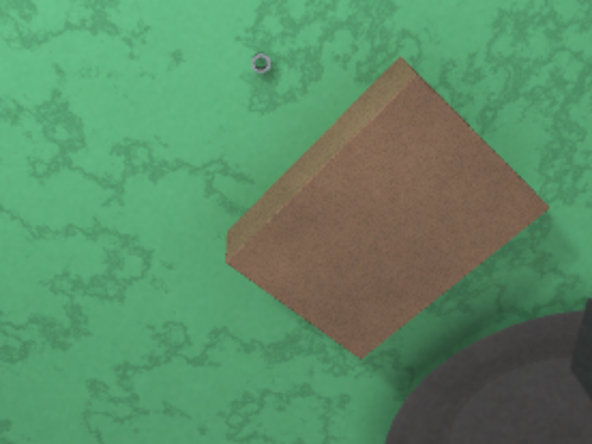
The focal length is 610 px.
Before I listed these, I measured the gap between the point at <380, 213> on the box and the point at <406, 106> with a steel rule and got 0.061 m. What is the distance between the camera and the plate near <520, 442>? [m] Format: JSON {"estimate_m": 0.483}
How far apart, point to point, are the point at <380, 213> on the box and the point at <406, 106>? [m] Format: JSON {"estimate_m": 0.061}
